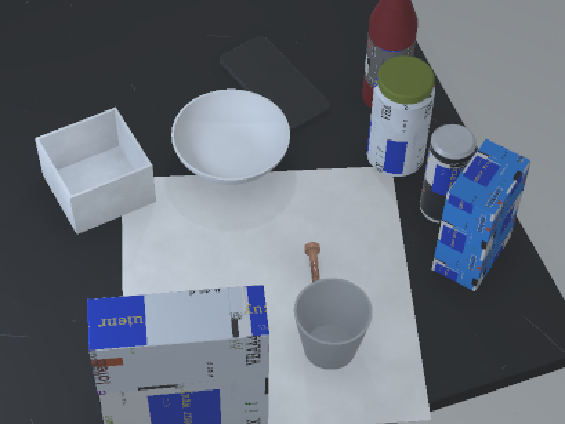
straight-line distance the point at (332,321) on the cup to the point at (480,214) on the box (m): 0.21
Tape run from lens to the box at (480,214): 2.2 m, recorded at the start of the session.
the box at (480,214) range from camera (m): 2.2
